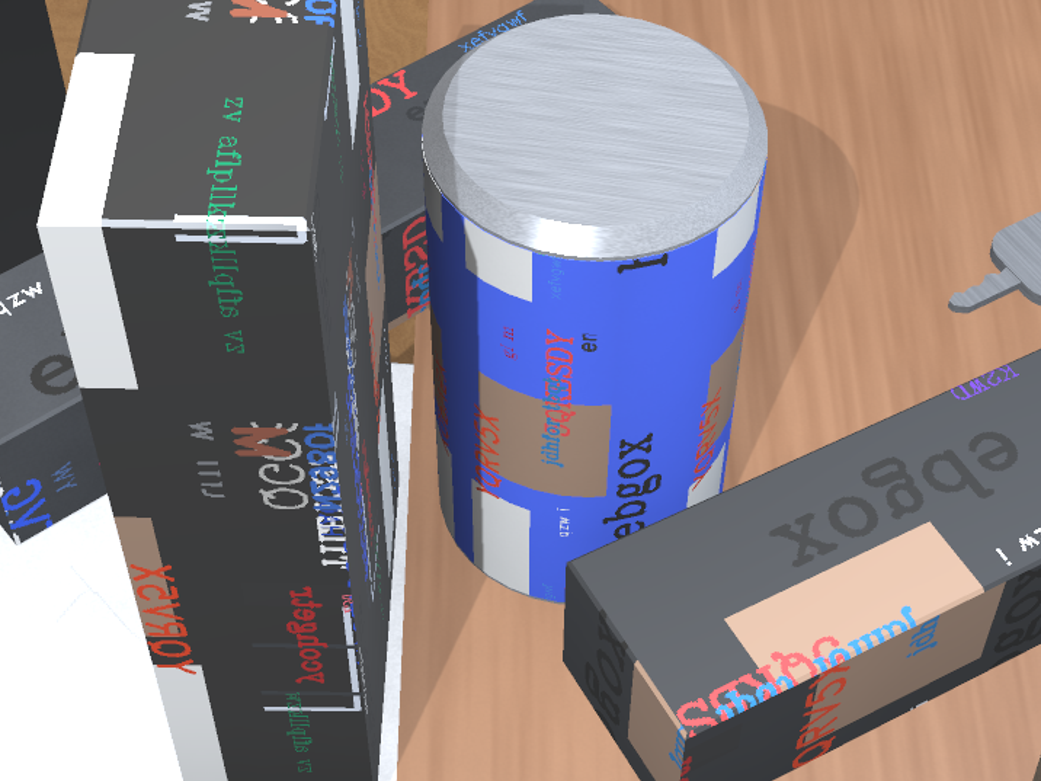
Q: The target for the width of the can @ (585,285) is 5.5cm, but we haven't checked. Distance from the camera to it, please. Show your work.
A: Physical span ≈ 6.3 cm
Endpoints: (431, 316), (748, 300)
Apparent span = √((748 - 431)² + (316 - 300)²) = 317 px
Focal length ≈ 2050 px
Depth = focal length · physical span / apparent span = 2050 · 6.3 / 317 = 40.7 cm
